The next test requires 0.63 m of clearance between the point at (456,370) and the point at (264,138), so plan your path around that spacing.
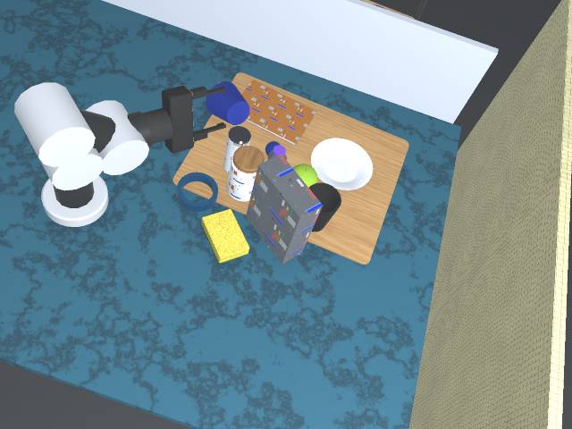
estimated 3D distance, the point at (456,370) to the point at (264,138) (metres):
0.75
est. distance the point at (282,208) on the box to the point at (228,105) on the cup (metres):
0.3
